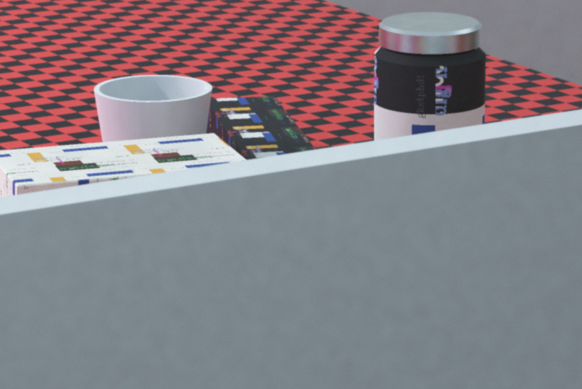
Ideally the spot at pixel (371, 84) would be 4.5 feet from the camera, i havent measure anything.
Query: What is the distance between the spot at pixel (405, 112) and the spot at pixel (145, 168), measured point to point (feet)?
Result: Around 0.6 feet.
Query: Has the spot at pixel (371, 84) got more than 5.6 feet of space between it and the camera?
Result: Yes.
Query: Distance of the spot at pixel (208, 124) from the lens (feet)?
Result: Around 6.3 feet.
